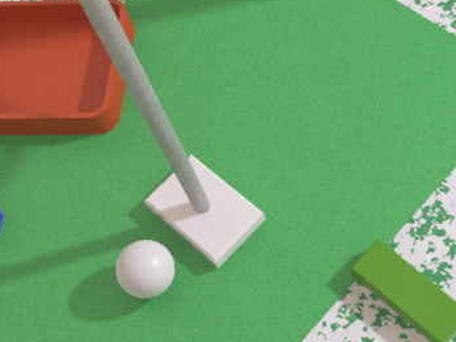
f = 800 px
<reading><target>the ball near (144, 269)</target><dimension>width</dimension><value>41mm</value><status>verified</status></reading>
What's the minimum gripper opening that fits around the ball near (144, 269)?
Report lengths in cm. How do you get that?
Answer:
Physical size: about 4.1 cm, as given
There's nothing to calculate: the width is 4.1 cm.
